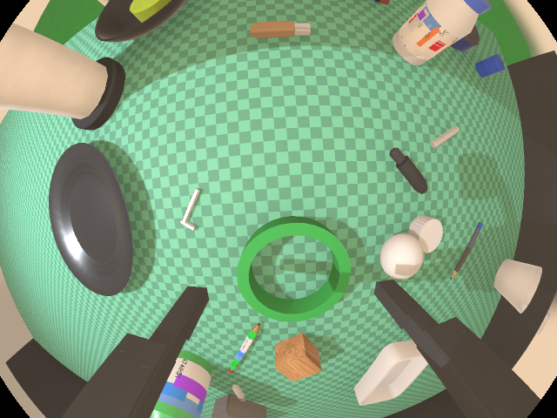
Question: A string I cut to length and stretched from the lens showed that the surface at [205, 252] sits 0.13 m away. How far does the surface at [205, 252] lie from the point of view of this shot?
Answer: 0.13 m

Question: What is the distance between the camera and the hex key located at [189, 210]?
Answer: 0.122 m

